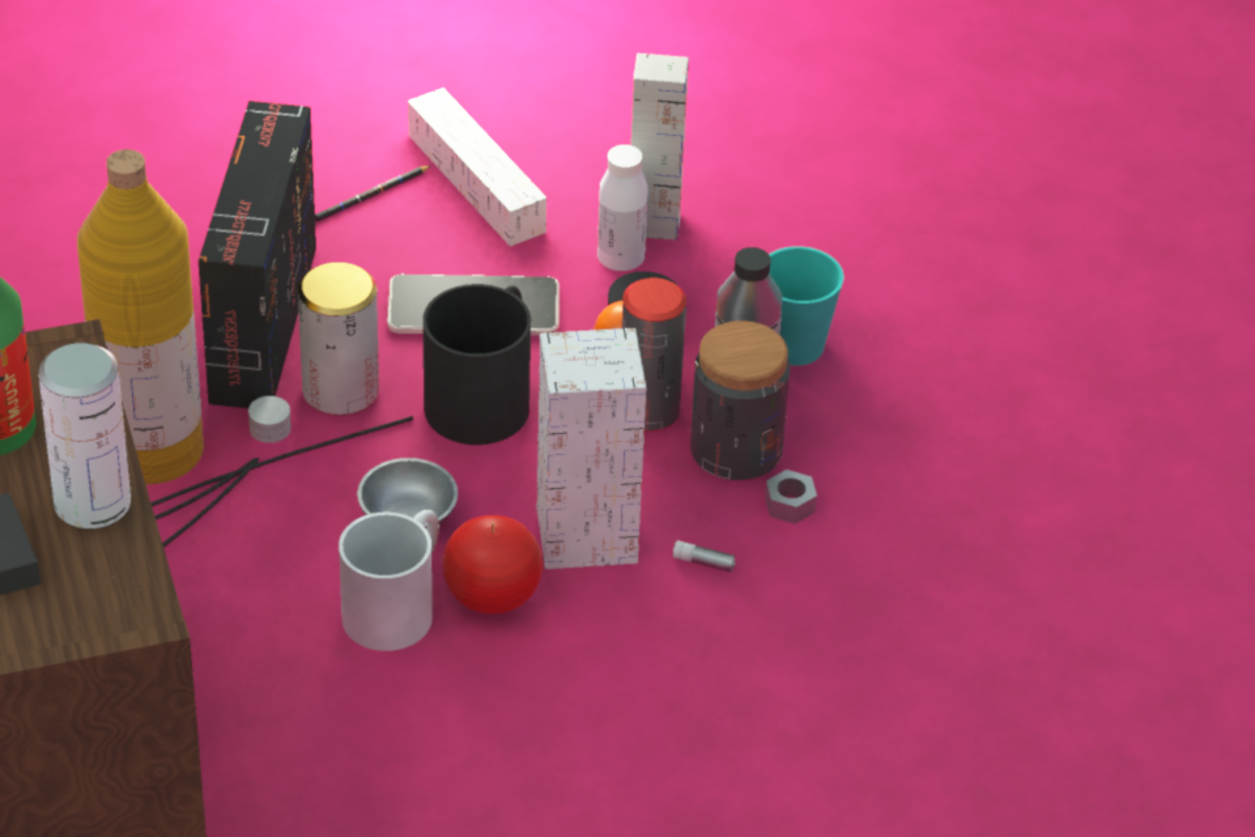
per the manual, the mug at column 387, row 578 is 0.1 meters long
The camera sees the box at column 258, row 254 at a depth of 2.6 meters.
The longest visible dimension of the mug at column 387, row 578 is 0.1 meters.
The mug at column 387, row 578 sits 2.4 meters from the camera.
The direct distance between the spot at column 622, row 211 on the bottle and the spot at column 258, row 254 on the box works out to 0.3 meters.
